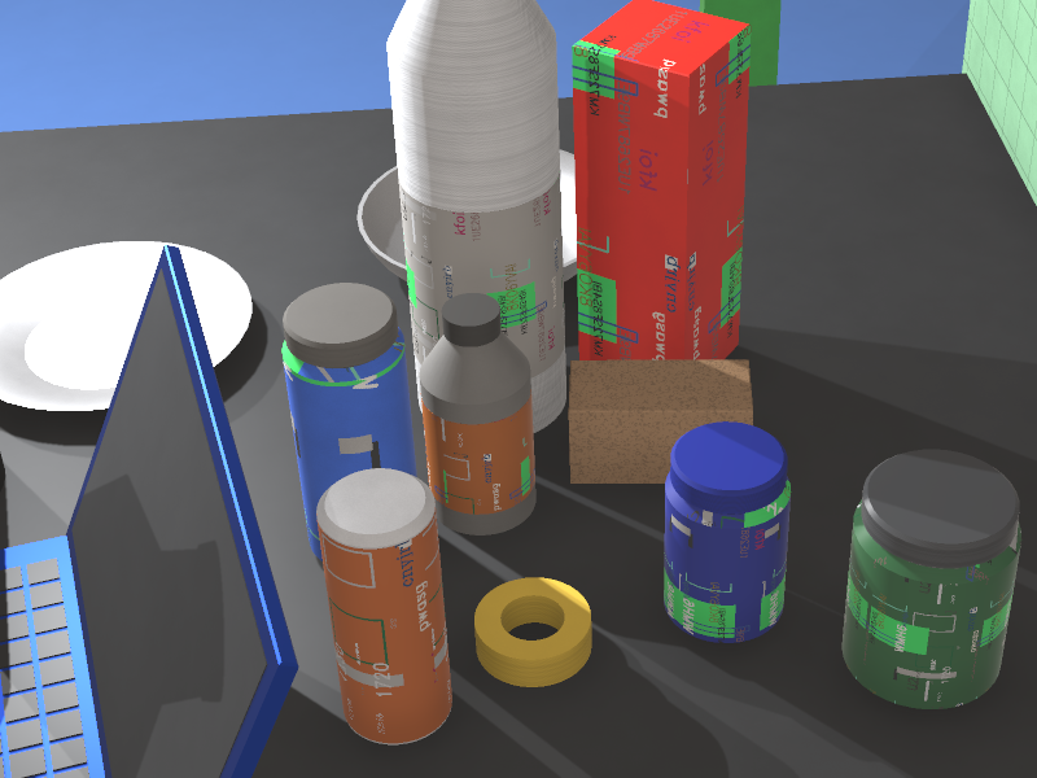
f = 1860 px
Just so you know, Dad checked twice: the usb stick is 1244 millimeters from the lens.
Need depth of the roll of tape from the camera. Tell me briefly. The range from the camera to the roll of tape is 909 millimeters.
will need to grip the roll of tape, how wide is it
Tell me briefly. Width-wise, the roll of tape comes in at 57 millimeters.
